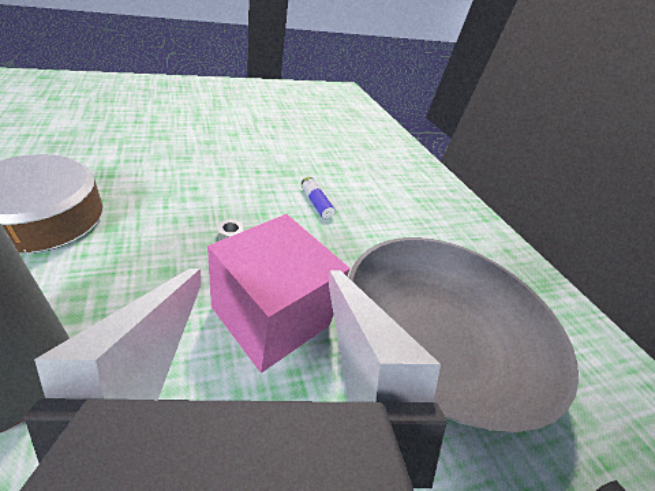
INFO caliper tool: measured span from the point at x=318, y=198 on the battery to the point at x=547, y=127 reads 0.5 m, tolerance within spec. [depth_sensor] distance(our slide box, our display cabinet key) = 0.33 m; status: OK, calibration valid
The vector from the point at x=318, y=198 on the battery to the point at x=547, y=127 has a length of 0.5 m.
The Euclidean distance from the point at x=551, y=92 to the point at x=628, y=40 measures 0.105 m.
